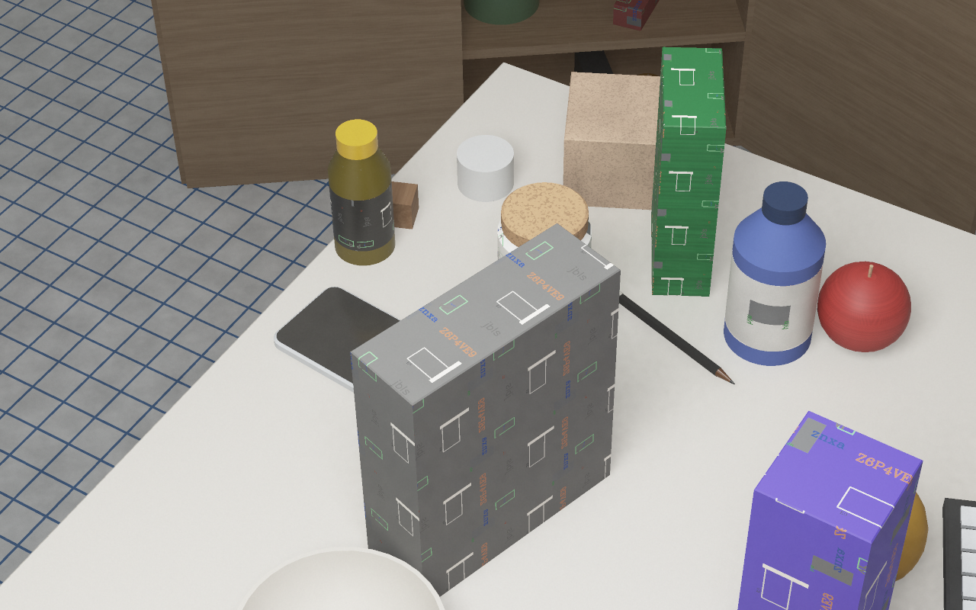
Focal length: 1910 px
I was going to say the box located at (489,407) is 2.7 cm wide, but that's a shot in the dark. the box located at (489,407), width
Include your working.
Distance ≈ 119.4 cm
Endpoints: (363, 494), (617, 336)
Size in pixels = √((617 - 363)² + (494 - 336)²) = 299 px
True size = distance · size in pixels / focal length = 119.4 · 299 / 1910 = 18.7 cm
